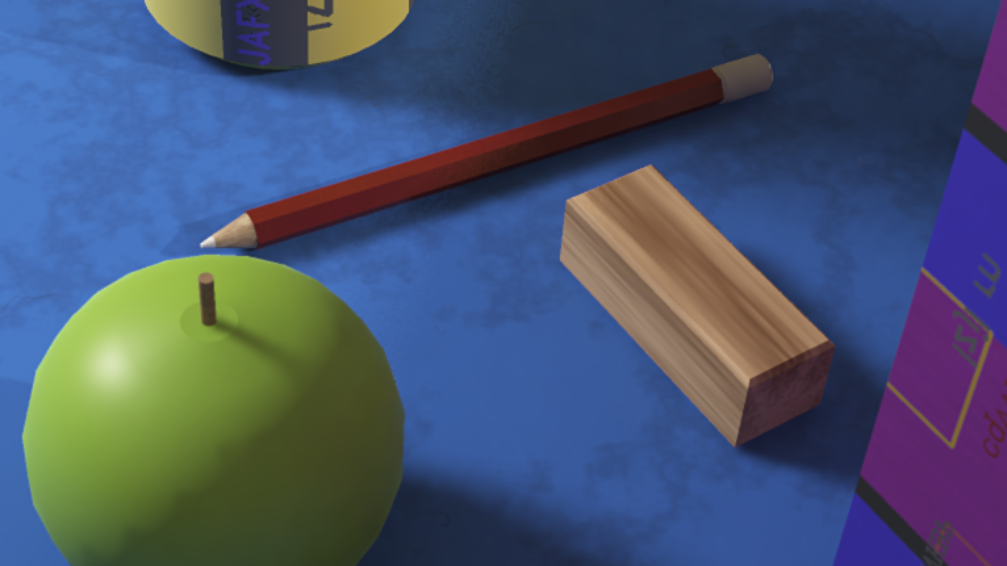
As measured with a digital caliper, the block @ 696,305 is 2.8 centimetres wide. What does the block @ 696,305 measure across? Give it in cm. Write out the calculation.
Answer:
Actual span = 2.8 cm (given)
No estimate is needed, so the answer is 2.8 cm.
